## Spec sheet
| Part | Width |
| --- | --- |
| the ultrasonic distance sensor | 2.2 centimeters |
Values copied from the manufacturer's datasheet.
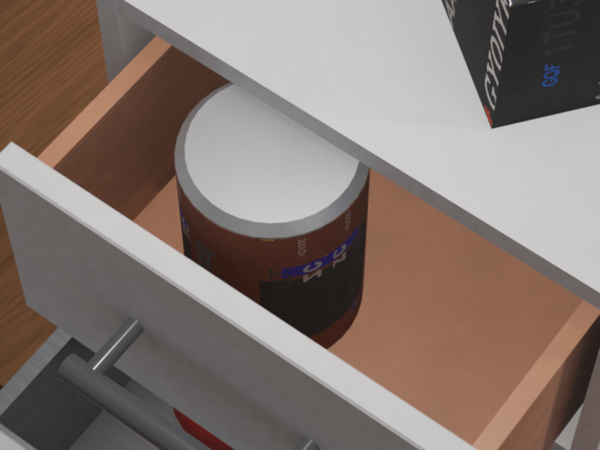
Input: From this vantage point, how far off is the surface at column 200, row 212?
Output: 70.2 centimeters
